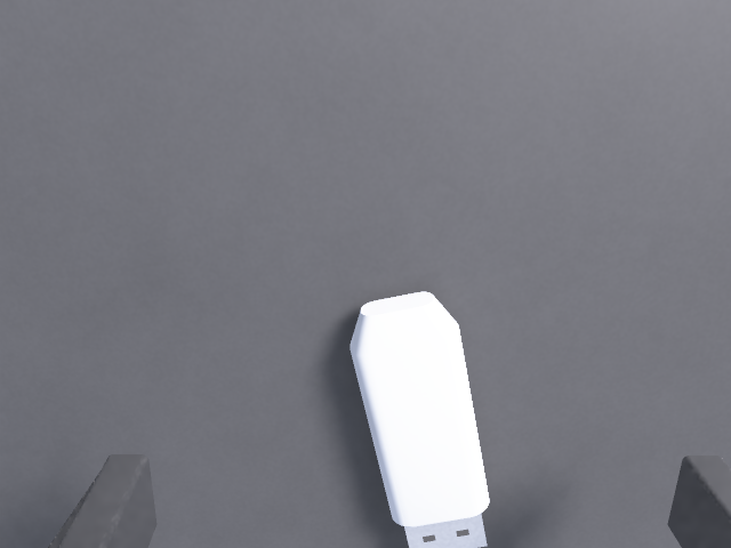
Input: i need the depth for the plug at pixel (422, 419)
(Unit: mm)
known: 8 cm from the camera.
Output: 80 mm, going by the figure you gave.
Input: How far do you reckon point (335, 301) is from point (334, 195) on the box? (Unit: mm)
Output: Straight line: 13 mm.
